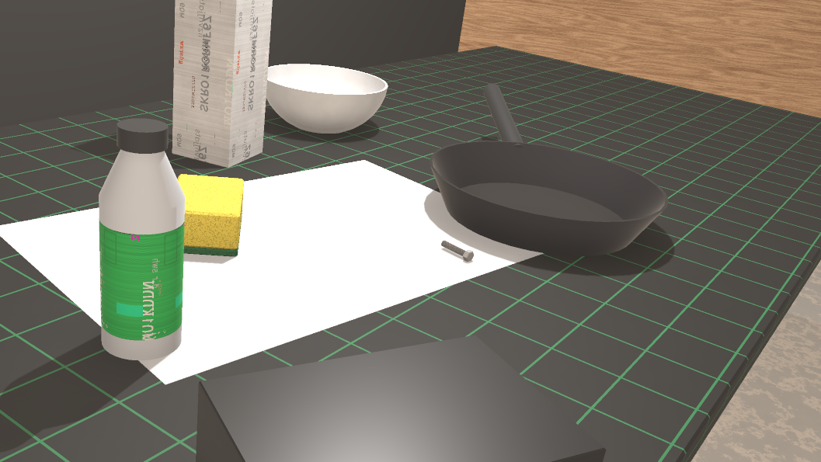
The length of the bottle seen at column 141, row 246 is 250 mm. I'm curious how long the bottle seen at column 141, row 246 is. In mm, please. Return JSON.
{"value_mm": 250}
